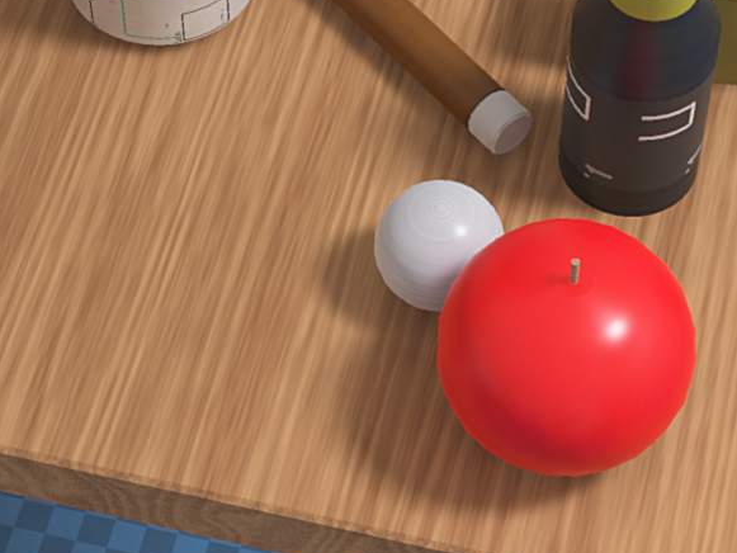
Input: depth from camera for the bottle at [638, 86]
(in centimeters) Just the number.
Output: 87.9
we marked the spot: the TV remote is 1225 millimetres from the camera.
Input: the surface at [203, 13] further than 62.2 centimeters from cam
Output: Yep
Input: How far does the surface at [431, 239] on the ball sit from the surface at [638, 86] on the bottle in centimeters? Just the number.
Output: 8.2
